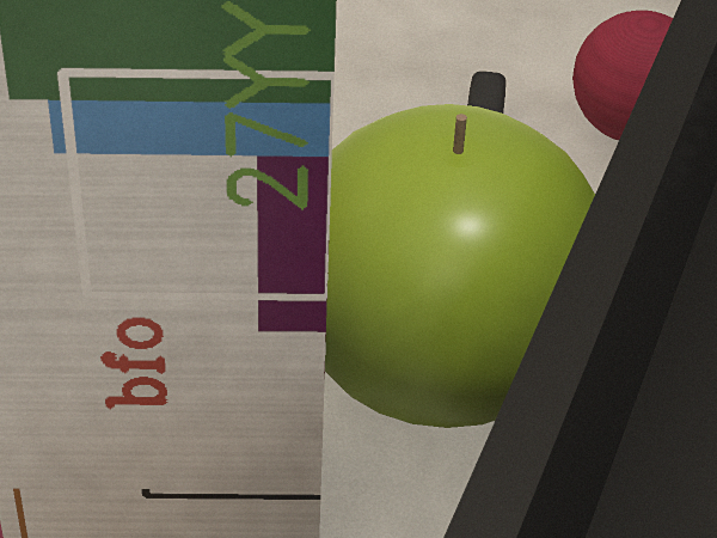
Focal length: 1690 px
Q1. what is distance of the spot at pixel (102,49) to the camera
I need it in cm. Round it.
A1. 25

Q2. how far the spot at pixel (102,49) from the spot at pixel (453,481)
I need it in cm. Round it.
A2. 20

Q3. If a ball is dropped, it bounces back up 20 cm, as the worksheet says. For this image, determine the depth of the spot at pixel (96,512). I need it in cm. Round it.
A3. 33

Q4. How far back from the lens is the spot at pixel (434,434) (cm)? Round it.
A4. 43

